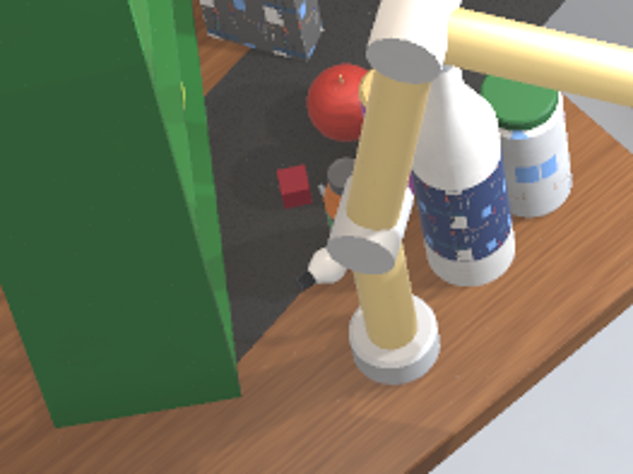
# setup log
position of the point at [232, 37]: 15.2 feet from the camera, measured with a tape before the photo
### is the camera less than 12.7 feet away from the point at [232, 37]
Nope.

